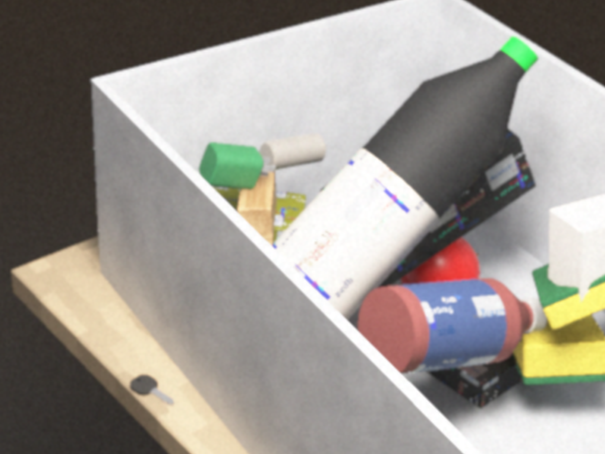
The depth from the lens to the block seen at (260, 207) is 1.249 m.
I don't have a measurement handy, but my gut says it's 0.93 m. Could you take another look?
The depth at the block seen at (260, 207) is 1.249 m.
